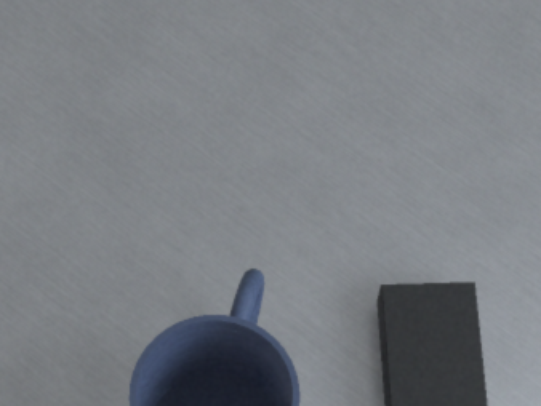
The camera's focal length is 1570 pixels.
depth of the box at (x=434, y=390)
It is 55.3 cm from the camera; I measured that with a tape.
55.3 cm

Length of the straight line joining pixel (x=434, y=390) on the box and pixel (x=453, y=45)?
15.3 cm

